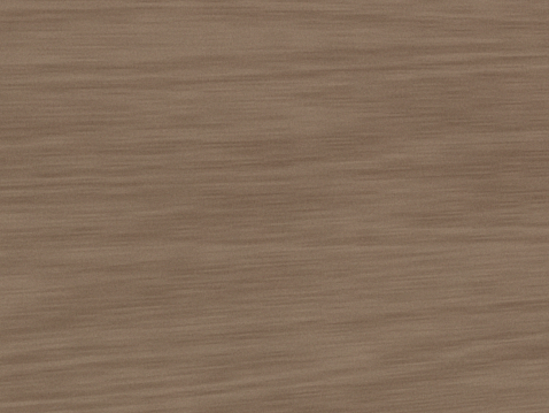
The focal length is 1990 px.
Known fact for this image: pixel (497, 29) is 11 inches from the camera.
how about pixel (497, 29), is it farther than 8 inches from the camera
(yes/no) yes
